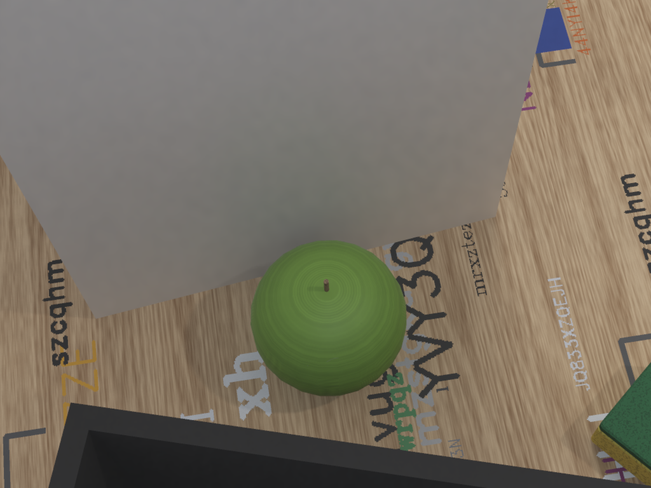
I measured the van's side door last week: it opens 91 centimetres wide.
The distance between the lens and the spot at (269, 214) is 57.4 centimetres.
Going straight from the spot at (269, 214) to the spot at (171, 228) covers 5.1 centimetres.
